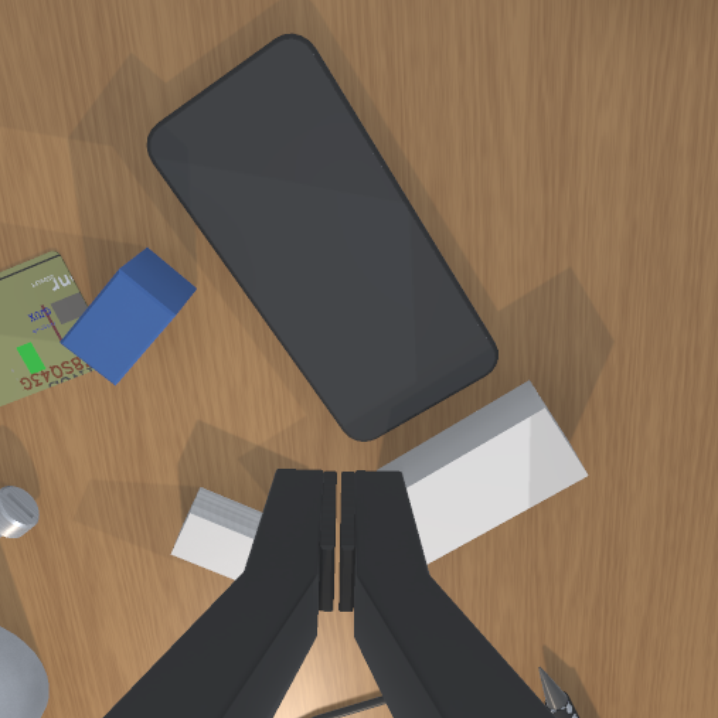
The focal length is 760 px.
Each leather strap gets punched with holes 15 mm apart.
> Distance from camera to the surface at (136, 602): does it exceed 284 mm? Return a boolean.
True
